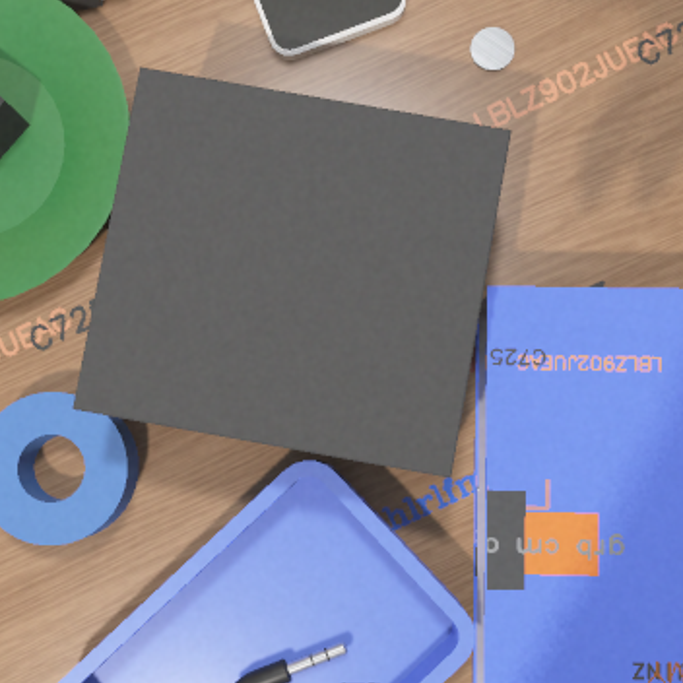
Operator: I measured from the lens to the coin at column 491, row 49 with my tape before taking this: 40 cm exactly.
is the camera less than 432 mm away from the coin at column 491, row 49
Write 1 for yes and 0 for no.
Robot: 1
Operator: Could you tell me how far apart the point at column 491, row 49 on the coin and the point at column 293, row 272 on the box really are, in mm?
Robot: 171
